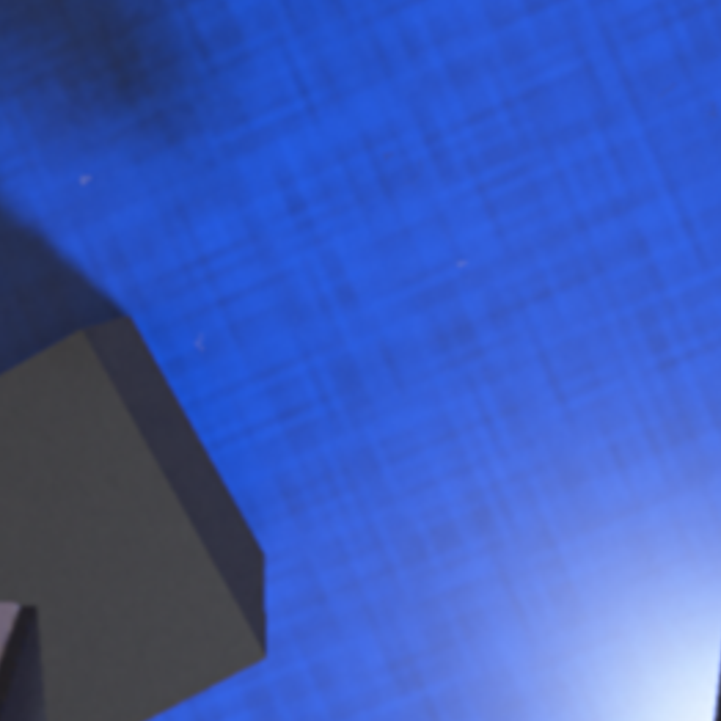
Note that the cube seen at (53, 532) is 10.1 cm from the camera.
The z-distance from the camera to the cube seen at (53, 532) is 10.1 cm.
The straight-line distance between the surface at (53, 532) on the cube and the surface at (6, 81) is 6.9 cm.
